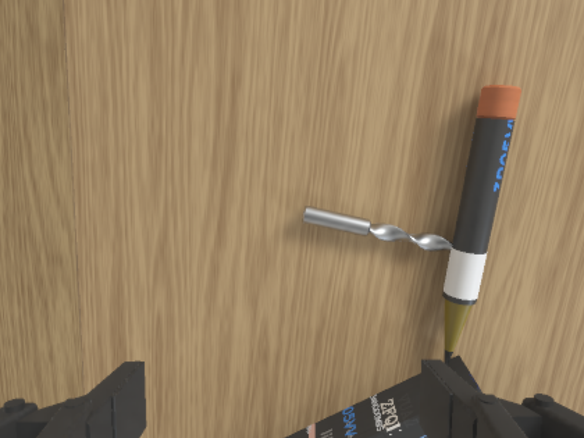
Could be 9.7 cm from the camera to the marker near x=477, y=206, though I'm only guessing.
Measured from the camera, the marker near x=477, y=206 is 18.2 cm away.
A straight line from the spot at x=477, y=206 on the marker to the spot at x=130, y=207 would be 16.5 cm long.
